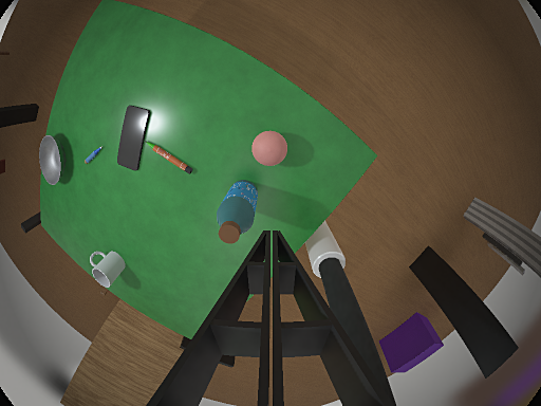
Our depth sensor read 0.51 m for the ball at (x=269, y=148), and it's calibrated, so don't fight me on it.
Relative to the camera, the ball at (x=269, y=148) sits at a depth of 0.51 m.
